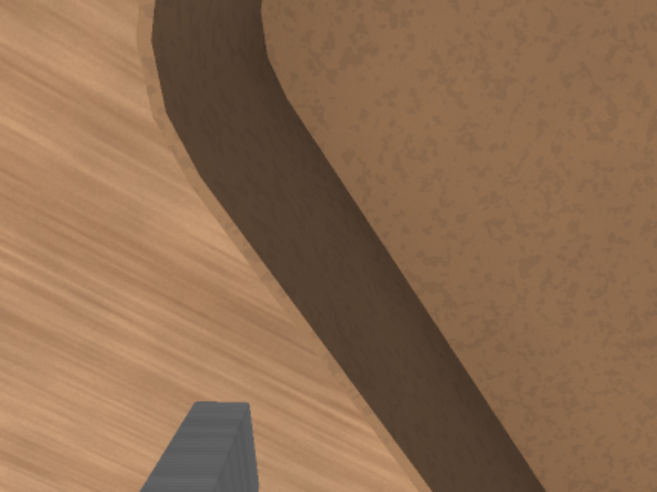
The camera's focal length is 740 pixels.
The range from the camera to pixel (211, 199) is 13.3 cm.
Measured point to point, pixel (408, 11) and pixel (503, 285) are 8.2 cm apart.
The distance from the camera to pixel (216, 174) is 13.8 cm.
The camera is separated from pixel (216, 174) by 13.8 cm.
